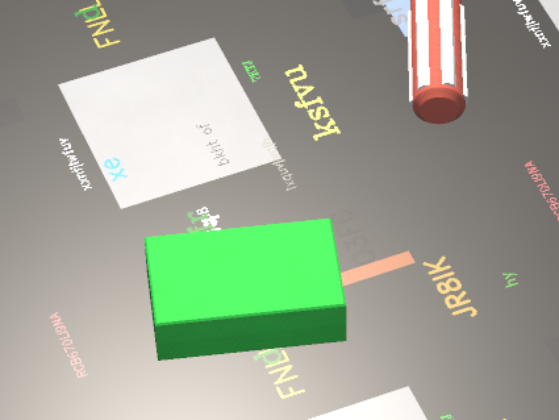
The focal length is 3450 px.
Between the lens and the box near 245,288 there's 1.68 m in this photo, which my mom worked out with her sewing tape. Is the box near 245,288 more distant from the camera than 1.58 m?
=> yes
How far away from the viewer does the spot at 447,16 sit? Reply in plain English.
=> 1.8 m from the camera.
